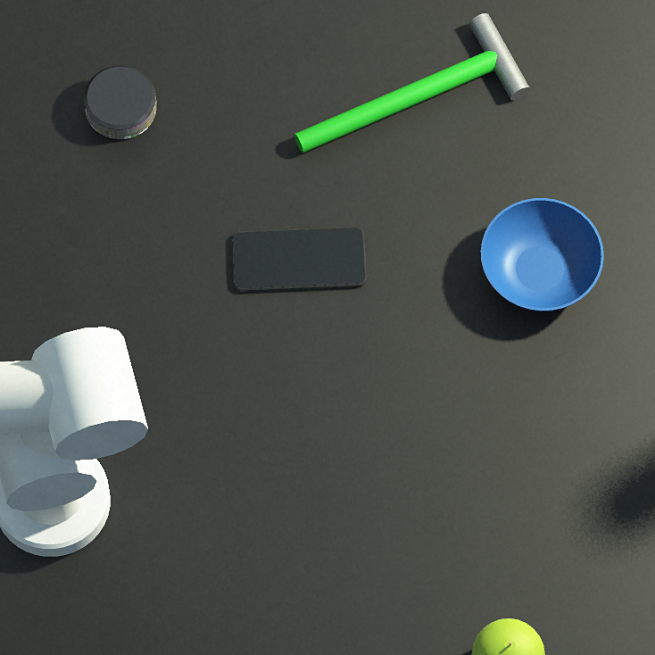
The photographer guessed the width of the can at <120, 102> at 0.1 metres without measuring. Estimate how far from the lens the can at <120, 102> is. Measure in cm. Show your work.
Physical size ≈ 8.4 cm
Opposite edges: (84, 102), (155, 102)
Size in pixels = 155 - 84 = 71 px
Focal length ≈ 3340 px
Depth = focal length × physical size / size in pixels = 3340 × 8.4 / 71 = 395.2 cm
